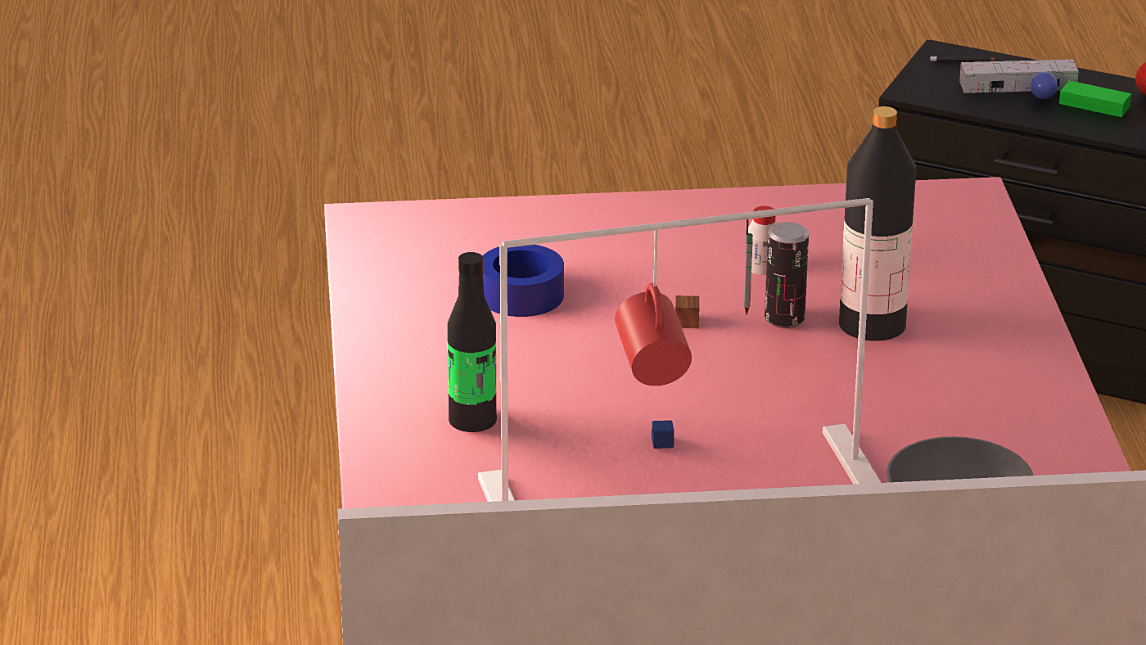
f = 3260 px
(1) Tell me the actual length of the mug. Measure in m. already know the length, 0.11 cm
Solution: 0.11 cm can't be right. It looks like about 0.11 m.
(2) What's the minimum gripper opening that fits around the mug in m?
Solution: About 0.07 m
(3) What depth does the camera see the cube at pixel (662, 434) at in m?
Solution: About 4.01 m
